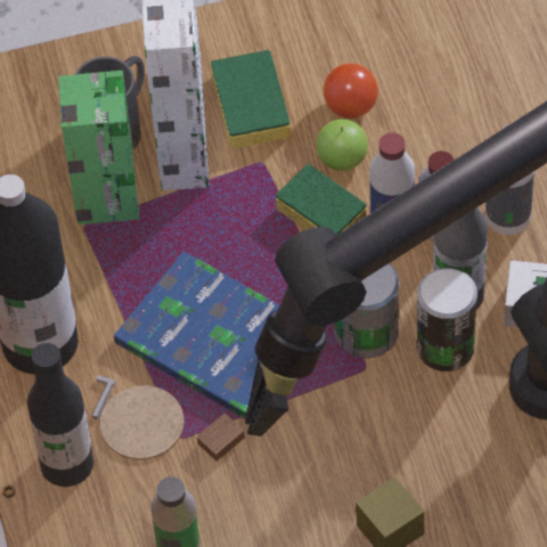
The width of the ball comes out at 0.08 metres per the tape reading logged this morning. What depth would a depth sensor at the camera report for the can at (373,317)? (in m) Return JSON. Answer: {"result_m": 4}
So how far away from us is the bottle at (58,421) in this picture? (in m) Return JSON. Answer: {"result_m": 3.84}
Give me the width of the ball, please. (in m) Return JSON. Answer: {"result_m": 0.08}
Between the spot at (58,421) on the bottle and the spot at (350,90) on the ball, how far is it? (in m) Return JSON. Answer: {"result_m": 0.74}
